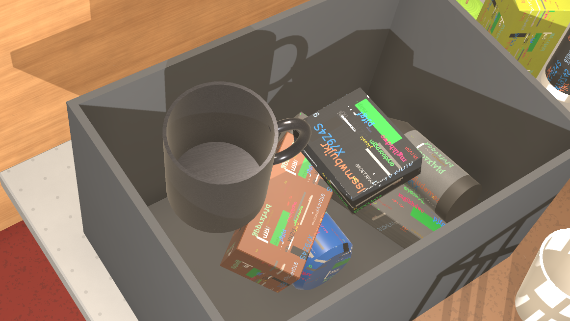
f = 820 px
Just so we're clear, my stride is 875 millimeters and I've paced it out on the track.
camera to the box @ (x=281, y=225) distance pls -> 738 millimeters
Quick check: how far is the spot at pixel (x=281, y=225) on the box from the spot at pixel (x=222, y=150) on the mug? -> 87 millimeters
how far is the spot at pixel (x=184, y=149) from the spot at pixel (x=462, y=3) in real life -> 453 millimeters
